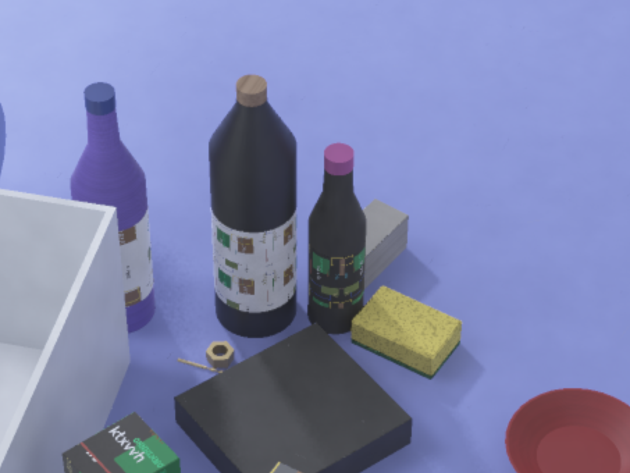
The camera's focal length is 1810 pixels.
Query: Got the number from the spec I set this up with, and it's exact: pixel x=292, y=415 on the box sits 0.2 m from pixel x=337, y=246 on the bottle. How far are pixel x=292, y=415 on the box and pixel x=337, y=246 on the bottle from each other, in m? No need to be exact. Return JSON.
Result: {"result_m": 0.2}
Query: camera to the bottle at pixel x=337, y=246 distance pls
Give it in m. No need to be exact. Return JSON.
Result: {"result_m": 2.1}
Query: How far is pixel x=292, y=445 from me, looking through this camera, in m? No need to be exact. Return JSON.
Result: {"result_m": 2}
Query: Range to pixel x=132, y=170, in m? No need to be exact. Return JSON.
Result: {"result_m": 2}
